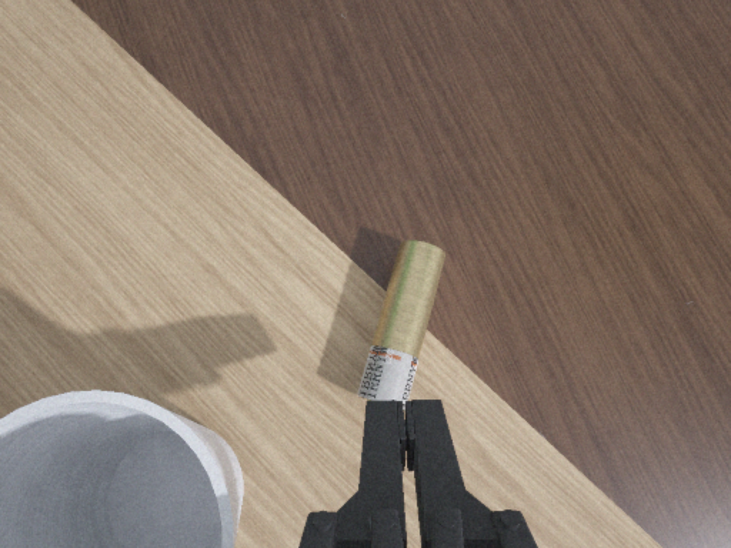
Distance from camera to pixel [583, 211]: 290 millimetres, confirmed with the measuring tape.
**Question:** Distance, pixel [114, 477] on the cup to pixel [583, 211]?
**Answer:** It comes to 284 millimetres.

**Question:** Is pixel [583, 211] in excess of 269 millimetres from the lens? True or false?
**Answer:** true

